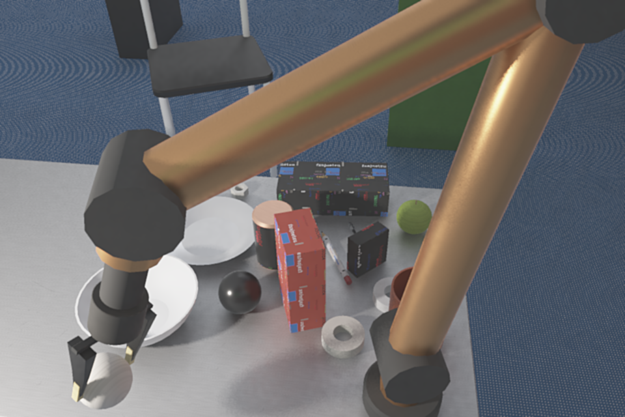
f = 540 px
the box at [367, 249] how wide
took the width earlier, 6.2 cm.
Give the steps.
Actual span ≈ 6.2 cm (as stated)
So the width is 6.2 cm.
